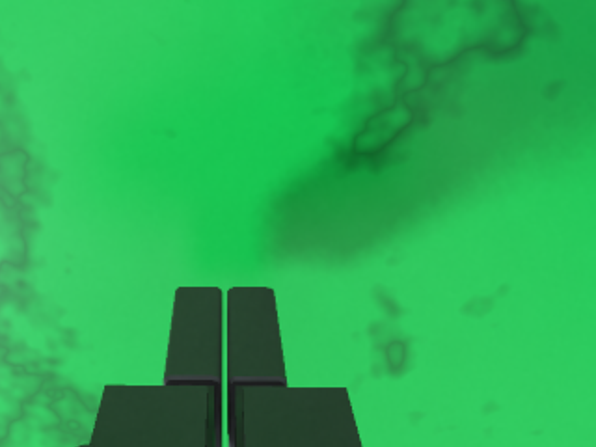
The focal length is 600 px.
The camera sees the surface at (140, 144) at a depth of 126 mm.
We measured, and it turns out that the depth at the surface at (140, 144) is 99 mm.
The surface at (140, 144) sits 99 mm from the camera.
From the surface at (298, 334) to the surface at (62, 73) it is 65 mm.
